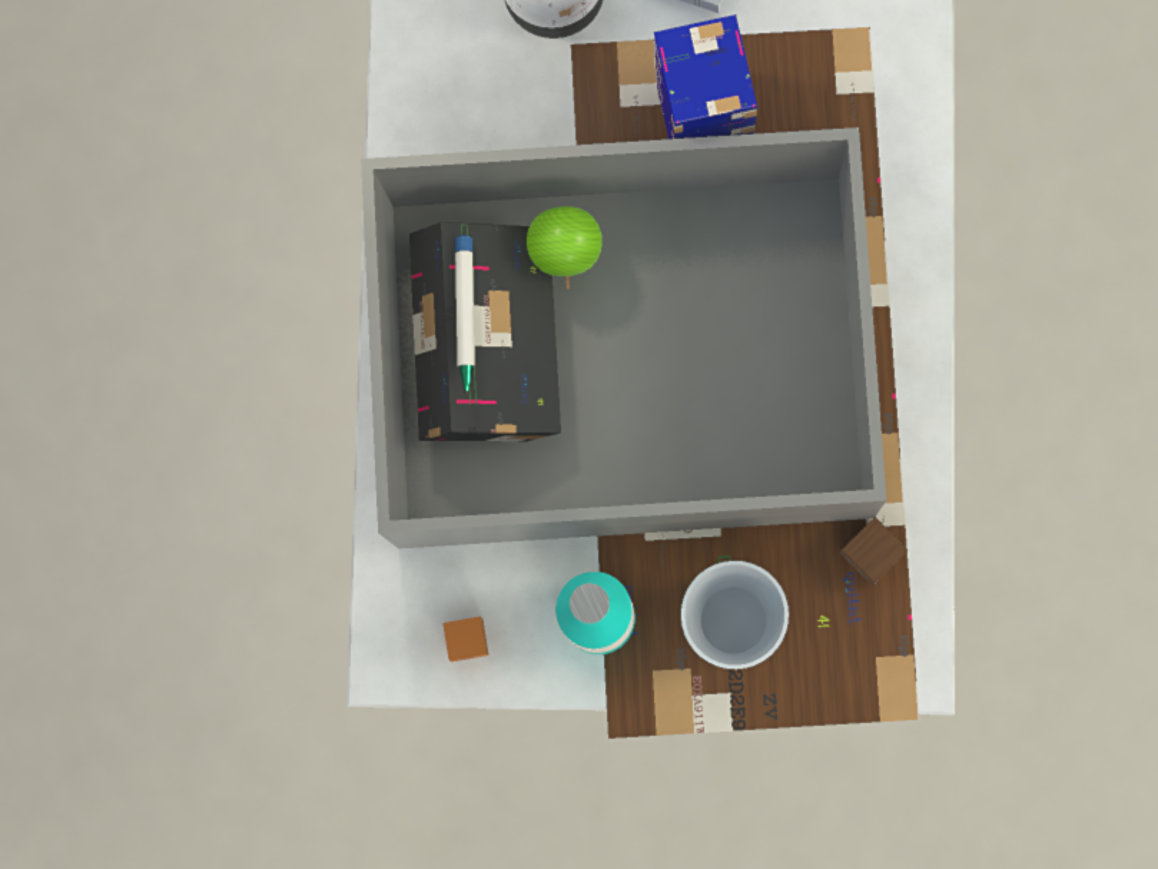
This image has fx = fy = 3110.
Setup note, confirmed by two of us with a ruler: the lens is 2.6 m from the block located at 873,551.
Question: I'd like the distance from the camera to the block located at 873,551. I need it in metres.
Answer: 2.6

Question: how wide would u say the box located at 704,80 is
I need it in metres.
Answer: 0.07

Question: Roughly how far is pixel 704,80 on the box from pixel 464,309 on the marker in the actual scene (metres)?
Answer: 0.28

